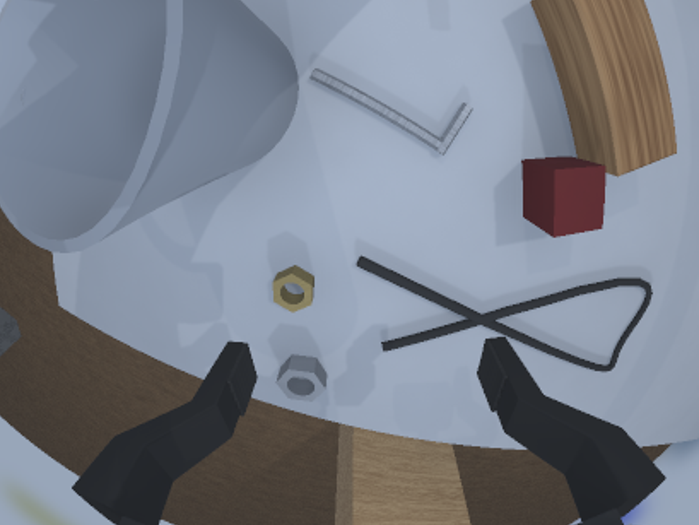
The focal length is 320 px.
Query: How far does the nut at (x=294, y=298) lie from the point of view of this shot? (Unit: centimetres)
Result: 16
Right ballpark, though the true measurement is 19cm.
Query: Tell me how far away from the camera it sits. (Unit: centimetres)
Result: 19
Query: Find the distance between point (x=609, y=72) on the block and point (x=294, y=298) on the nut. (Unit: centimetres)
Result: 21
